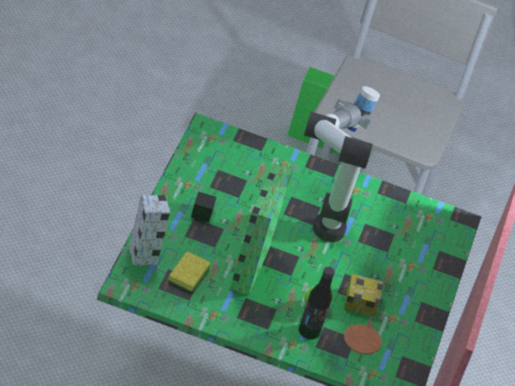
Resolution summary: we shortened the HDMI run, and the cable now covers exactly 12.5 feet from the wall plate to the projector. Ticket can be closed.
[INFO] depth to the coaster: 17.2 feet.
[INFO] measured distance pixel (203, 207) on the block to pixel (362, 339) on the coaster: 1.9 feet.
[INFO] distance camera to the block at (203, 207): 17.8 feet.
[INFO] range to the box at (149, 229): 17 feet.
